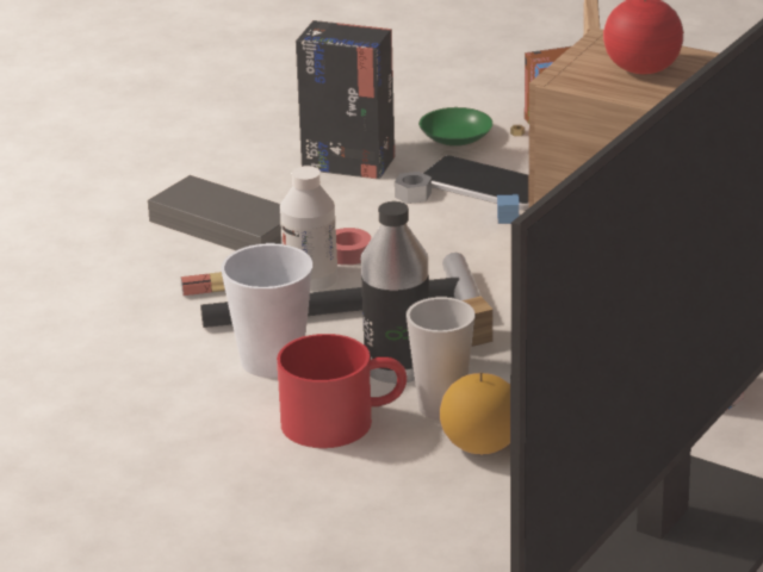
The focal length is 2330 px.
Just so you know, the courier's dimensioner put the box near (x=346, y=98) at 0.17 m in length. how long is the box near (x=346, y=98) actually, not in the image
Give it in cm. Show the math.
Actual size = 17.0 cm (as stated)
Answer: 17.0 cm
